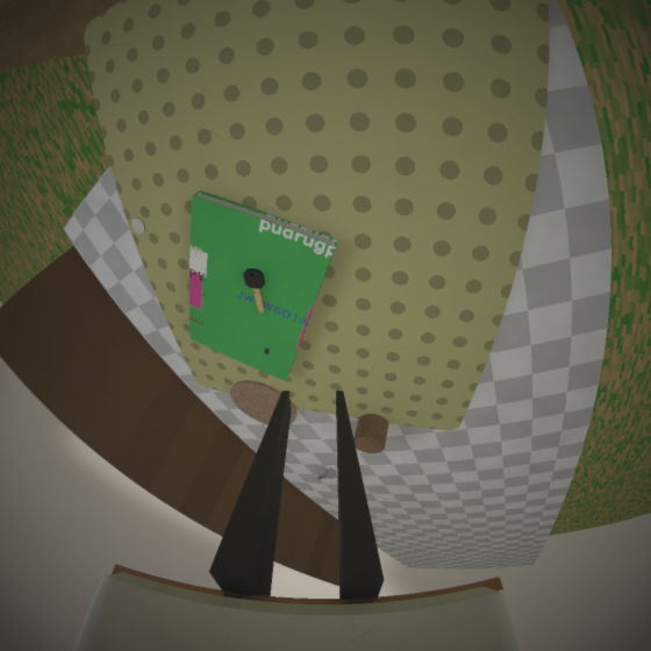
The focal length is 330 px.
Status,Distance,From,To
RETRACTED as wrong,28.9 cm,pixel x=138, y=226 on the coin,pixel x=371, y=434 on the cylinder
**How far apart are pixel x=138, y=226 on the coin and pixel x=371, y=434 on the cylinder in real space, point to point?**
Around 34.6 cm.

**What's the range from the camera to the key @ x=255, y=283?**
Maybe 28 cm.

